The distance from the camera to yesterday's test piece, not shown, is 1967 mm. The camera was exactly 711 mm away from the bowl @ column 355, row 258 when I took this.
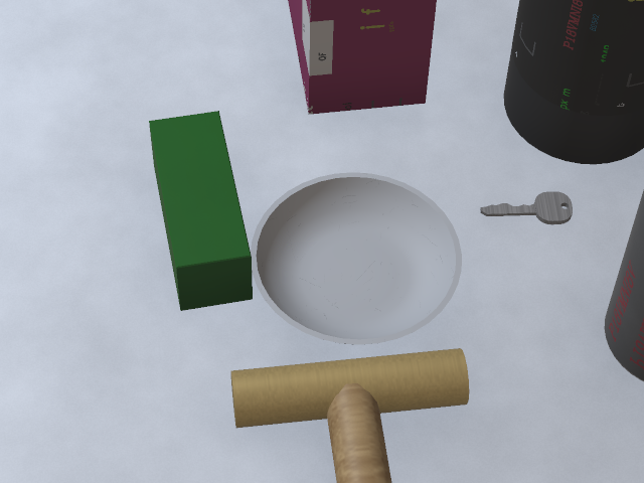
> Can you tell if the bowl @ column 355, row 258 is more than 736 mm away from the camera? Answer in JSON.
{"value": false}
